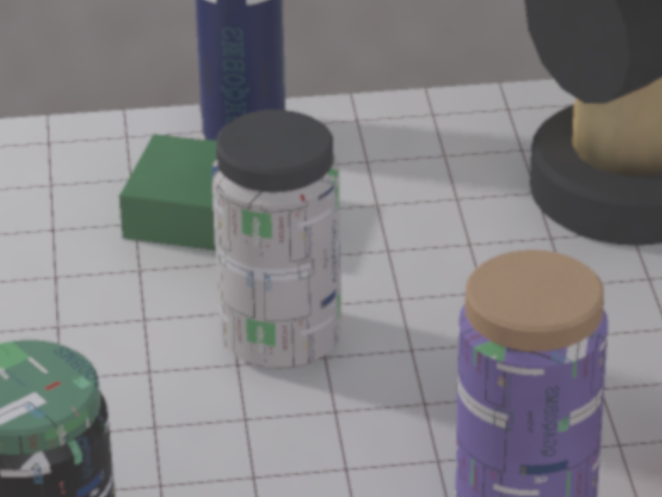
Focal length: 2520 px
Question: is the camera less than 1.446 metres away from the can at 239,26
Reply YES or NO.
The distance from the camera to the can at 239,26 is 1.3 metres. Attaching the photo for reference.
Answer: YES

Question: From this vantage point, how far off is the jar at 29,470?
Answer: 1.016 metres

